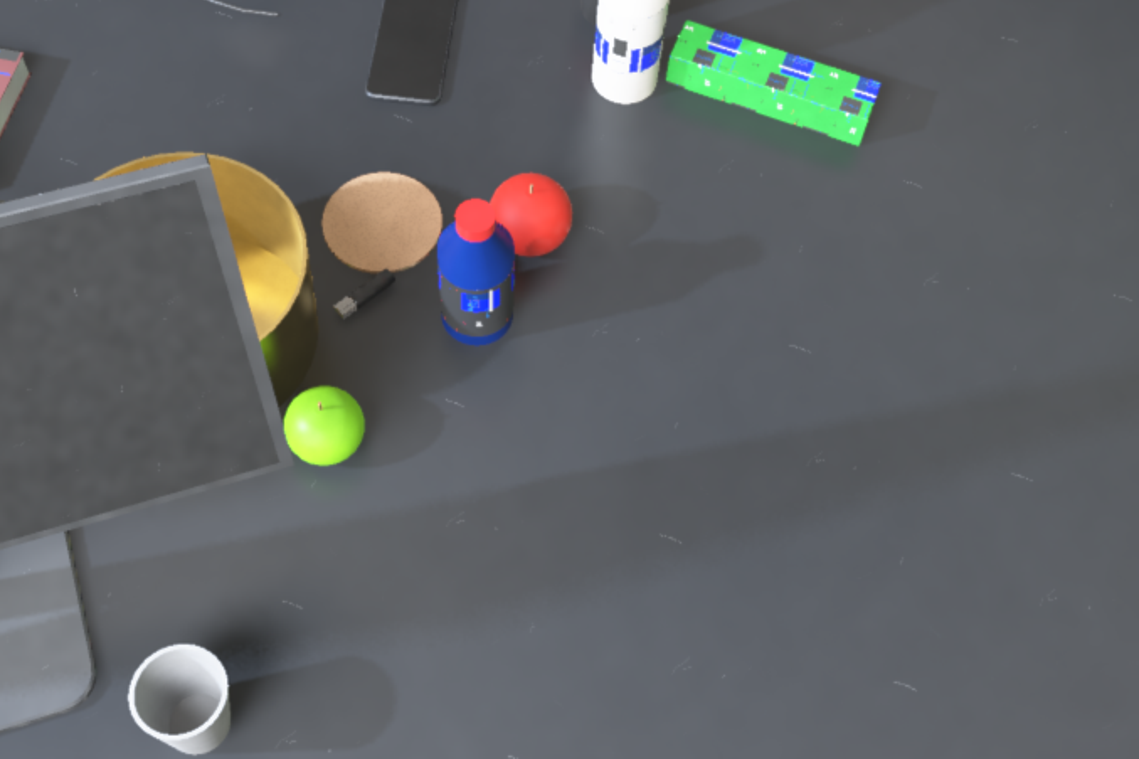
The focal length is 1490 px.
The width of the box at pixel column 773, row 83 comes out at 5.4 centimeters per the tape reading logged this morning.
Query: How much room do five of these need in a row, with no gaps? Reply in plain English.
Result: It works out to 27 centimeters.
